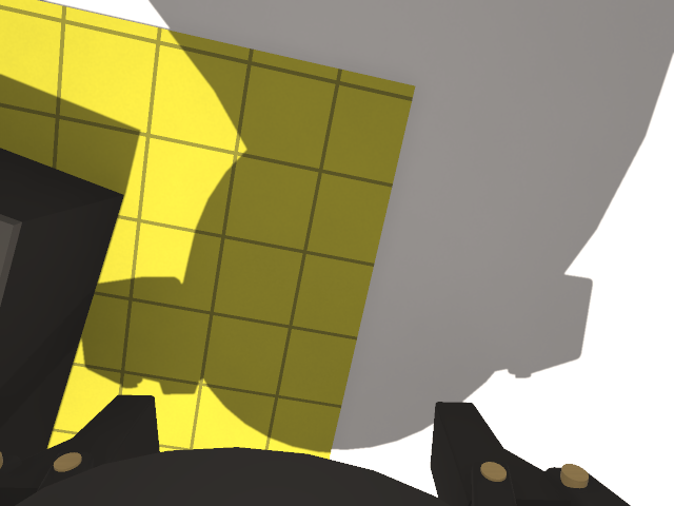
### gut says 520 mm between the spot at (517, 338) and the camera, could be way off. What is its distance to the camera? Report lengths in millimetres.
139 mm

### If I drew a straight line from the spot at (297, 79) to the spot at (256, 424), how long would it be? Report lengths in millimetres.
102 mm

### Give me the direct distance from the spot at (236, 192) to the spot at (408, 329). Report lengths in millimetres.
64 mm

